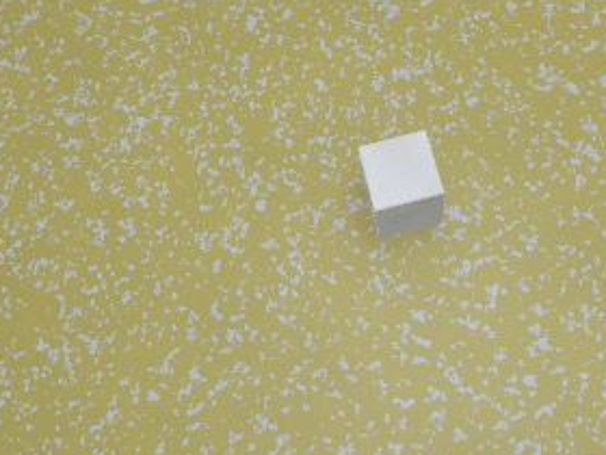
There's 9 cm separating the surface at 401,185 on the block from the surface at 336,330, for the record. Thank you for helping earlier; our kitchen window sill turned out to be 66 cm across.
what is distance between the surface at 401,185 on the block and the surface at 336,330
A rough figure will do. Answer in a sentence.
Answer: No need to estimate: it's 9 cm.
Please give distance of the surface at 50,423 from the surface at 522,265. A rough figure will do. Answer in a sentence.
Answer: It comes to 28 cm.
